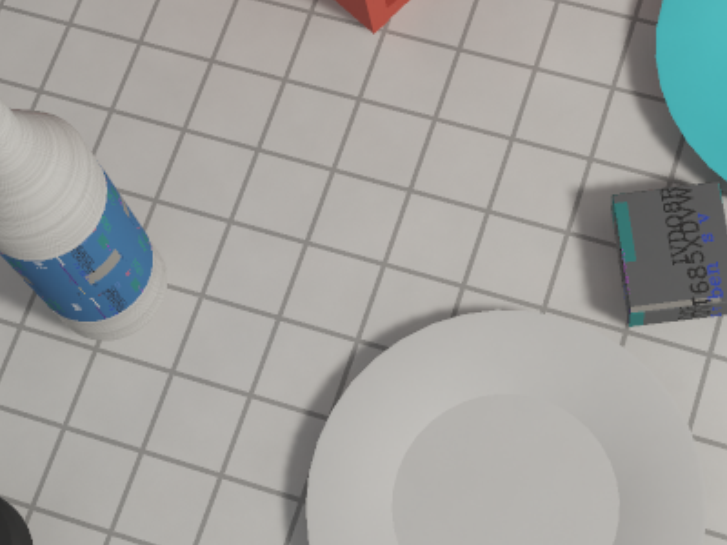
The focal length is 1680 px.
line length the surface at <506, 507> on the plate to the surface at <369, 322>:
5.8 inches
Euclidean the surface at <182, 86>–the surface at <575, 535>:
15.8 inches
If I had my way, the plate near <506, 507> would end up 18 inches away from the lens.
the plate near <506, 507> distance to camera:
40 inches
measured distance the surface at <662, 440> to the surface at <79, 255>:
14.2 inches
